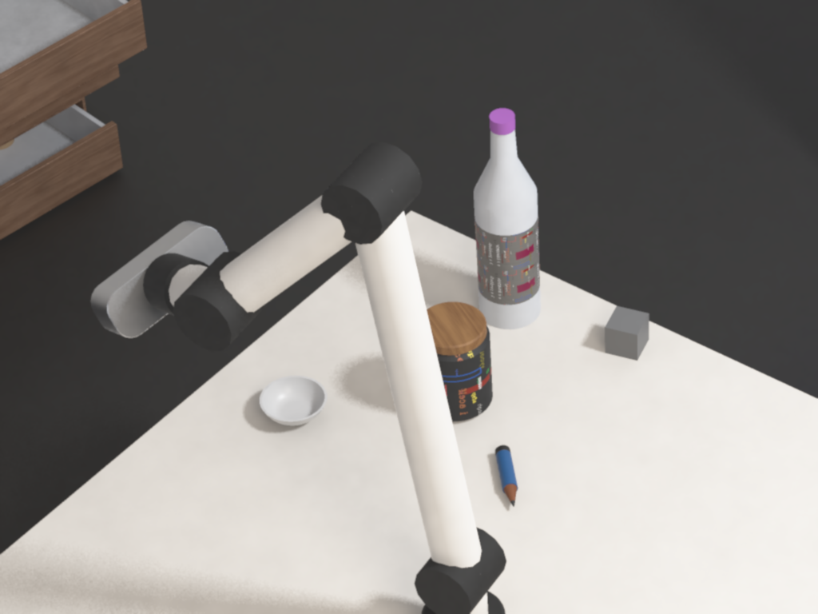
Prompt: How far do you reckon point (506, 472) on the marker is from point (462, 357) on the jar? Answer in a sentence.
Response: Going straight from point (506, 472) on the marker to point (462, 357) on the jar covers 0.14 m.

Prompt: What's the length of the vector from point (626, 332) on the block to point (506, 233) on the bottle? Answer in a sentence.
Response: A straight line from point (626, 332) on the block to point (506, 233) on the bottle would be 0.19 m long.

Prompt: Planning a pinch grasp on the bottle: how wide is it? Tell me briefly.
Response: Width-wise, the bottle comes in at 0.07 m.

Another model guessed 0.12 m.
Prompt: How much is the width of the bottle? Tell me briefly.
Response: The width across the bottle works out to 0.07 m.

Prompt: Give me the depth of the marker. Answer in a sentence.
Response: The range from the camera to the marker is 3.67 m.

